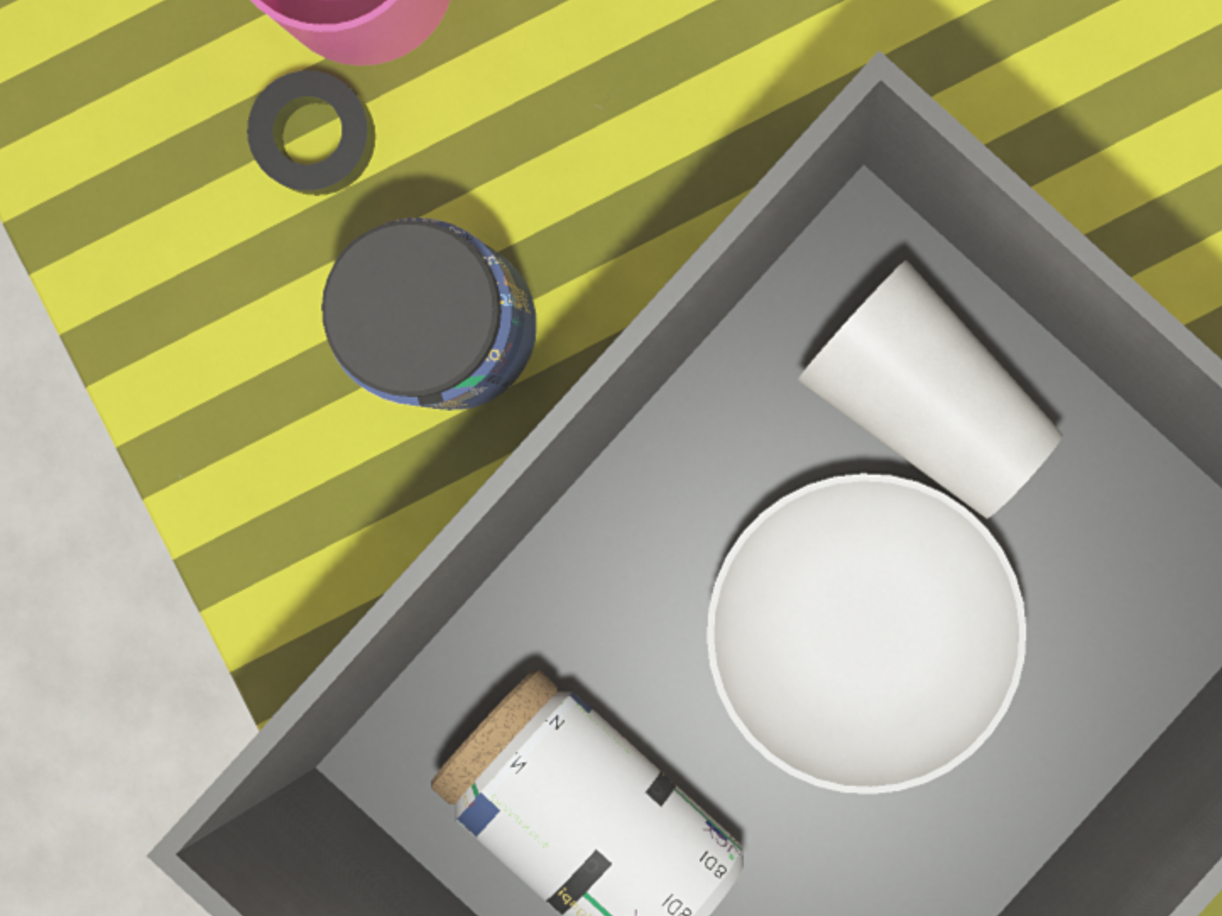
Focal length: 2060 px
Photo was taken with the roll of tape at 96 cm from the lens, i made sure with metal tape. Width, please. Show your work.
Distance from the camera = 96.0 cm, as given
Edge pixels: (265, 87), (356, 178)
Size in the image = sqrt((356 - 265)^2 + (178 - 87)^2) = 129 px
True size = distance from the camera * size in the image / focal length = 96.0 * 129 / 2060 = 6.0 cm
